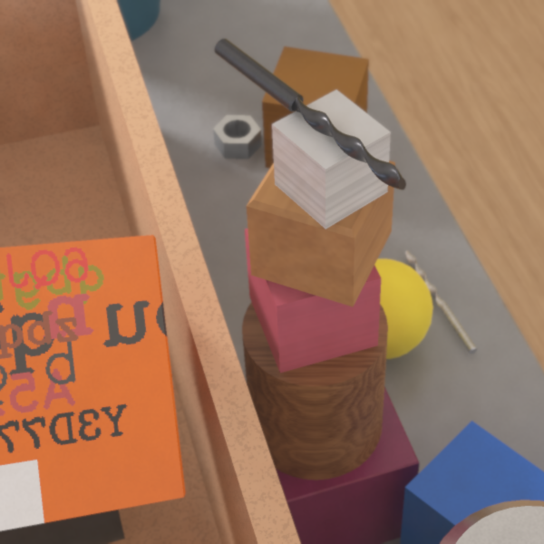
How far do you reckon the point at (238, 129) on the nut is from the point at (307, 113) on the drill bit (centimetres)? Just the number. 27.1
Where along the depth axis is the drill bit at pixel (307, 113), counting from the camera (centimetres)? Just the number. 30.2
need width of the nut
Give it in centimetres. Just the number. 2.1
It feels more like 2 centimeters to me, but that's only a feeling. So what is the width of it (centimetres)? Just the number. 2.1
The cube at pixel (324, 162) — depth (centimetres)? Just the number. 29.6
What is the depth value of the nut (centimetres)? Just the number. 56.8
